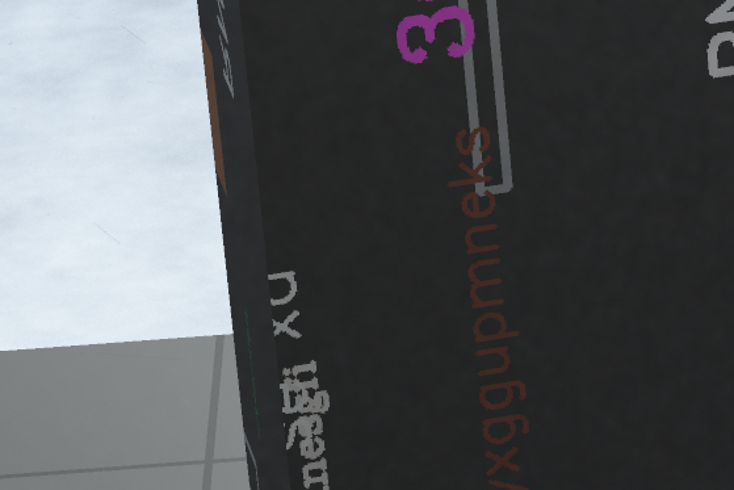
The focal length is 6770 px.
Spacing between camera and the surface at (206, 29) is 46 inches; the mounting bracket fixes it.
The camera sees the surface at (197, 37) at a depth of 132 inches.
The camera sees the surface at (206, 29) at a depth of 46 inches.
